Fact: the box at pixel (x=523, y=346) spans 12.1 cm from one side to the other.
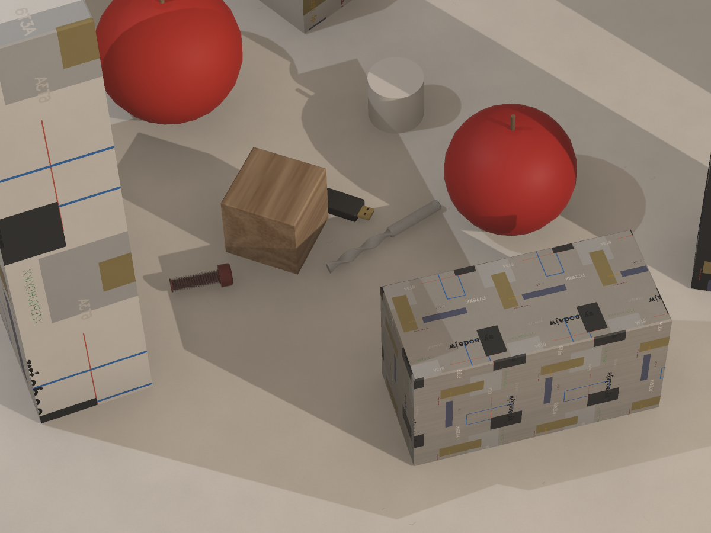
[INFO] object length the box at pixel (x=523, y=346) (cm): 19.5
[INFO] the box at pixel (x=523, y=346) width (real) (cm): 12.1
